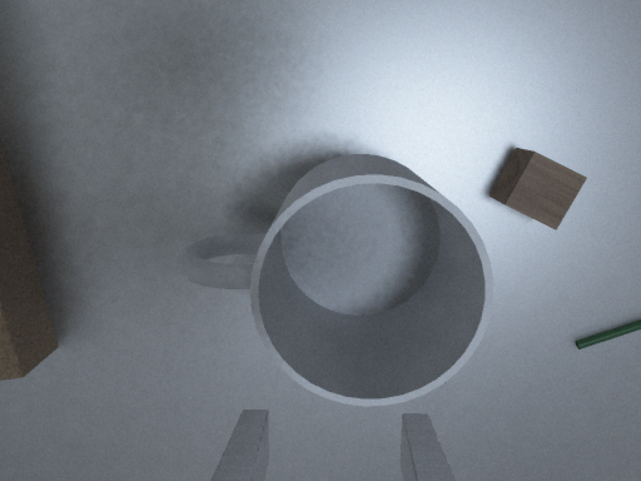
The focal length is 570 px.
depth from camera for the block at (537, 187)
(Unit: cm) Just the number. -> 26
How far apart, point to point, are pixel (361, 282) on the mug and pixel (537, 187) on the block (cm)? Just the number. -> 9.8
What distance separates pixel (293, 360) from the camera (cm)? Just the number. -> 21.9
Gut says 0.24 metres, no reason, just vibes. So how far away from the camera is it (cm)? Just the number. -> 21.9
